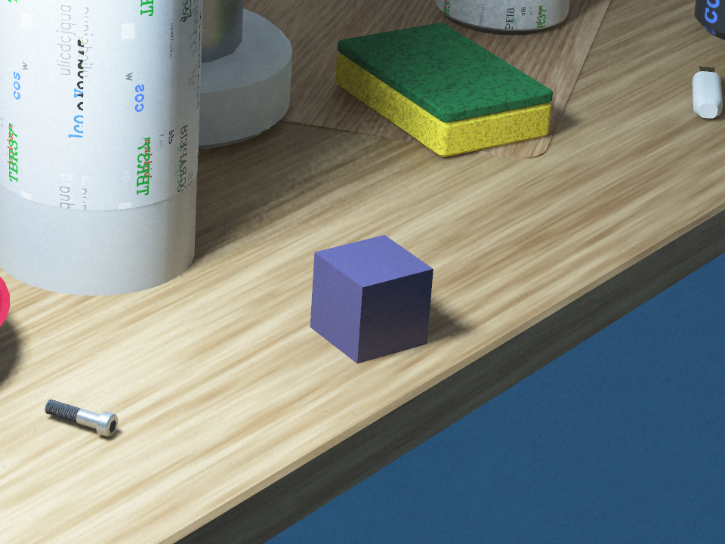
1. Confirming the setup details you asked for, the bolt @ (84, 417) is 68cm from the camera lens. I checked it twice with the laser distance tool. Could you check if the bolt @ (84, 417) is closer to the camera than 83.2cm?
Yep.
